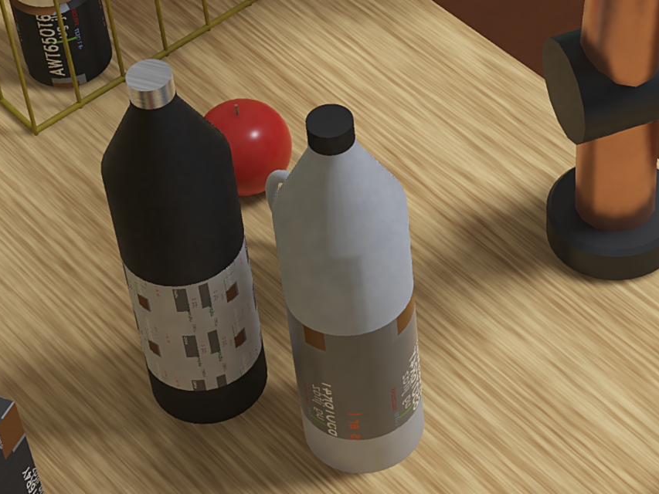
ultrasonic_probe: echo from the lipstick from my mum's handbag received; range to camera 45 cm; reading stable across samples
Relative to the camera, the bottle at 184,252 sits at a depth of 136 cm.
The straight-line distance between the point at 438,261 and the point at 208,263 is 27 cm.
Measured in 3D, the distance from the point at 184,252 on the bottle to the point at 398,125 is 38 cm.
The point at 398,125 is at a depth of 169 cm.
